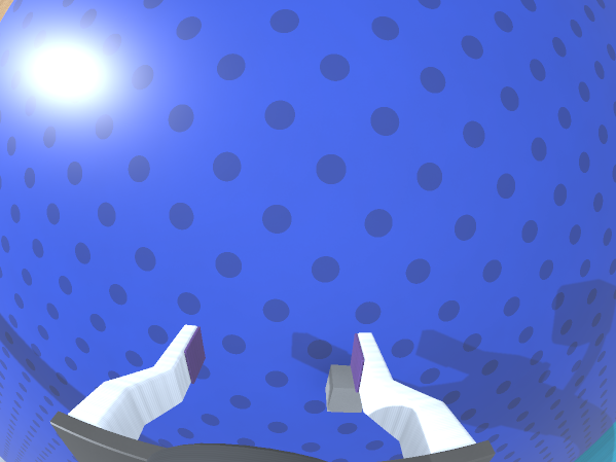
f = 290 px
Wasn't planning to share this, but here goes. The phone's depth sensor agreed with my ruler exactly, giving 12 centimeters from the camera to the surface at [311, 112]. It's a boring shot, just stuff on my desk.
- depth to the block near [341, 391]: 13 centimeters
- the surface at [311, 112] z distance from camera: 12 centimeters
